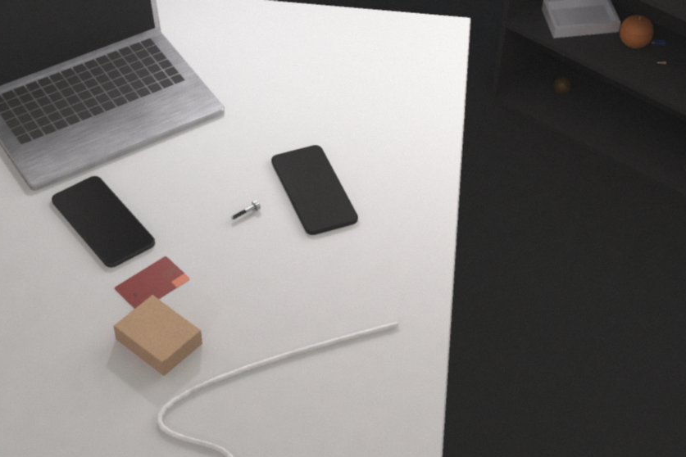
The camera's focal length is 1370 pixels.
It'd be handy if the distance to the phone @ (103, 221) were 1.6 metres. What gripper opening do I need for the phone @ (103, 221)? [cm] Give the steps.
Distance from the camera ≈ 187.0 cm
Edges: (83, 238), (123, 203)
Size in pixels = √((123 - 83)² + (238 - 203)²) = 53 px
True size = distance from the camera · size in pixels / focal length = 187.0 · 53 / 1370 = 7.2 cm
